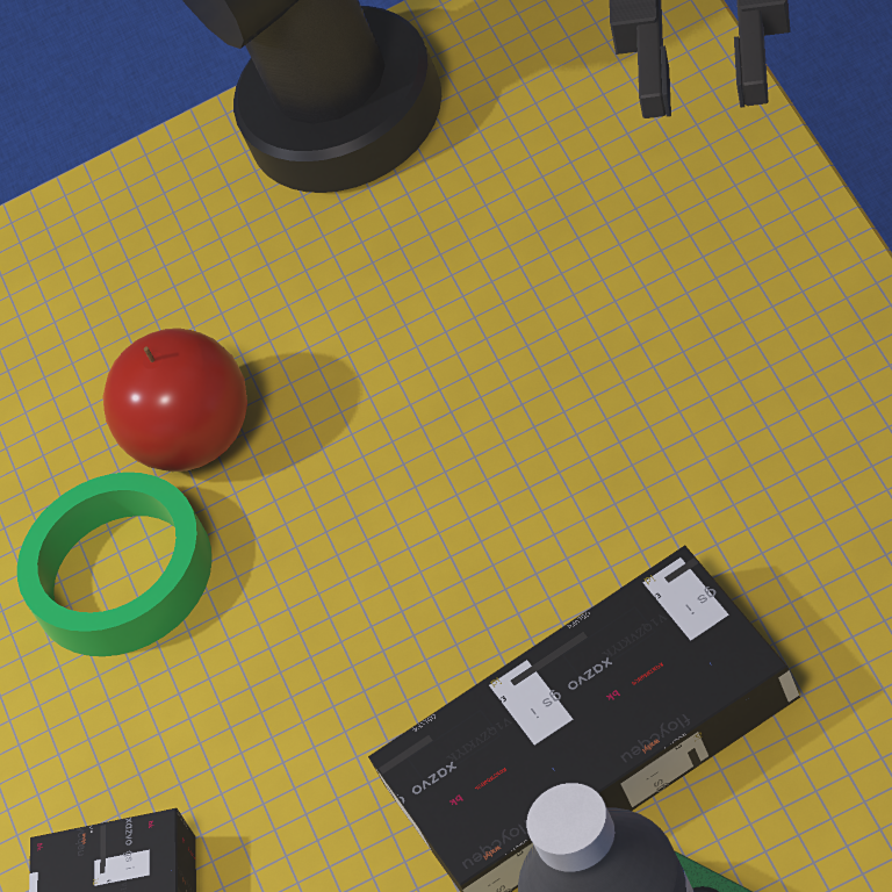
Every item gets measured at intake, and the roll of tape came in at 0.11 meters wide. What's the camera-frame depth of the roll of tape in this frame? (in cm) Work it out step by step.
Actual size ≈ 11.0 cm (given)
Opposite edges: (33, 613), (195, 515)
Apparent size = √((195 − 33)² + (613 − 515)²) = 189 px
Focal length ≈ 3810 px
Distance = focal length × actual size / apparent size = 3810 × 11.0 / 189 = 221.7 cm
